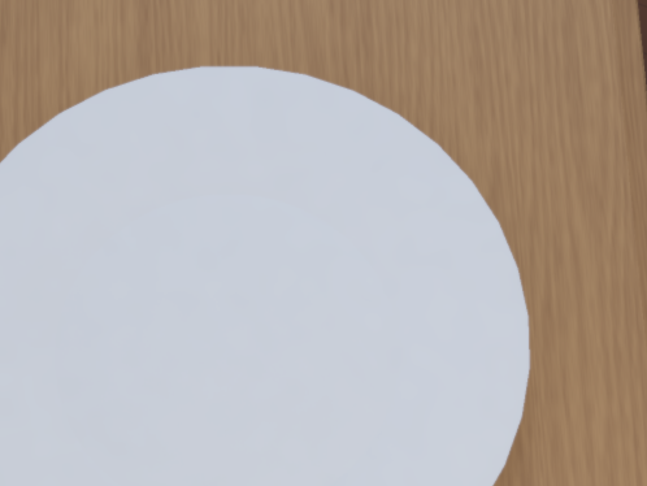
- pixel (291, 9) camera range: 99.9 centimeters
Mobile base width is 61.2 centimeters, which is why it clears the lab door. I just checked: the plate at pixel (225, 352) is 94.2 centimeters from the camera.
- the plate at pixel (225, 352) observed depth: 94.2 centimeters
